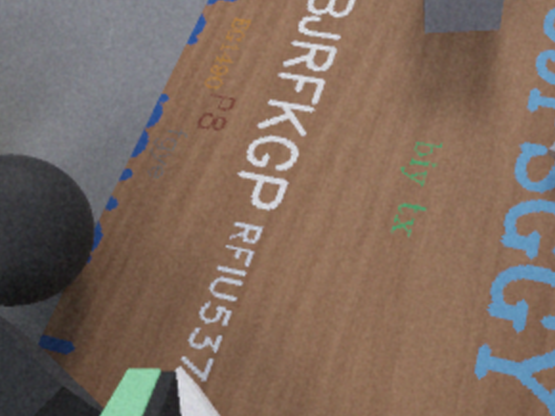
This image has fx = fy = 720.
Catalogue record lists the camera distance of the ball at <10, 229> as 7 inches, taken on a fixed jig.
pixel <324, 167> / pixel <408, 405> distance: 3 inches
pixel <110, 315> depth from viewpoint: 8 inches
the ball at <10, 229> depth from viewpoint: 7 inches
